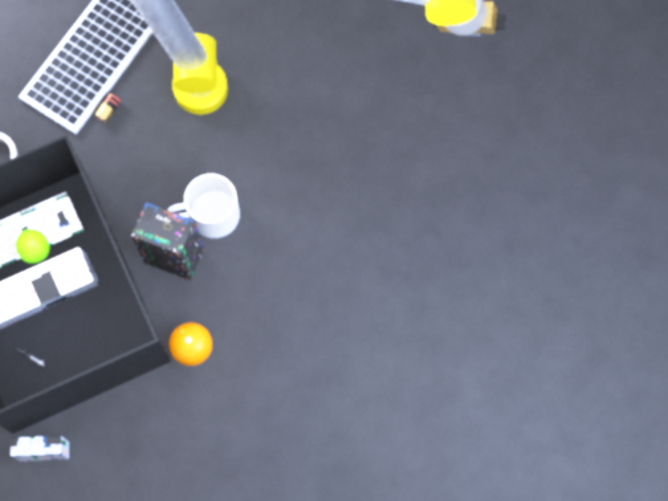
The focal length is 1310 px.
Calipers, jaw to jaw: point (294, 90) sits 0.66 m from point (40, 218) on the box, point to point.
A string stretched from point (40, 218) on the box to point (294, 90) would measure 0.66 m.
